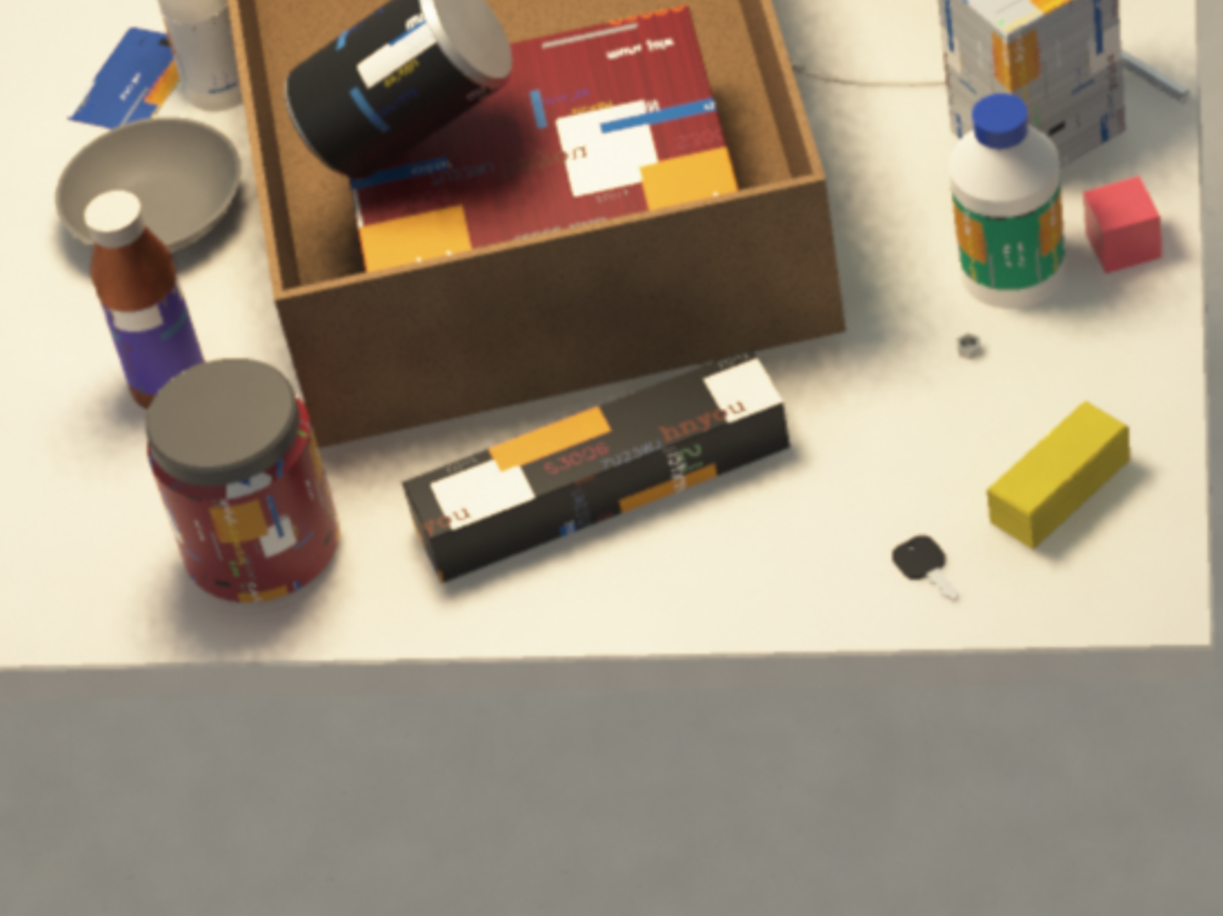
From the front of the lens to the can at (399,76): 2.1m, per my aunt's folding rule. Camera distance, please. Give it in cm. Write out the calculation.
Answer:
Distance from the camera = 210.0 cm (your figure)
There's nothing to calculate: the depth is 210.0 cm.
